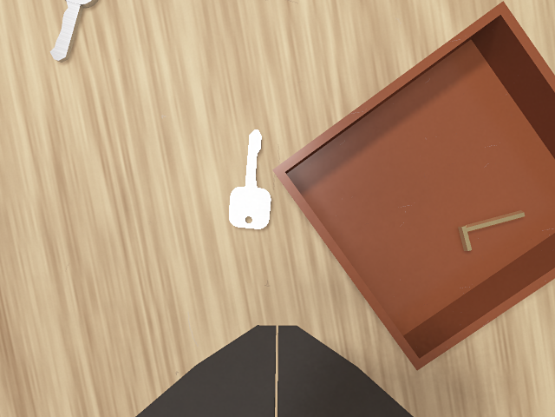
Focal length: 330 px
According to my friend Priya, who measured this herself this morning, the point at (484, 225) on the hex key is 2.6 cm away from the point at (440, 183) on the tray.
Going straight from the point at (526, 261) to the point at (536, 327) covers 3.6 cm.
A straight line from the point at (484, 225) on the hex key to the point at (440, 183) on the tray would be 2.6 cm long.
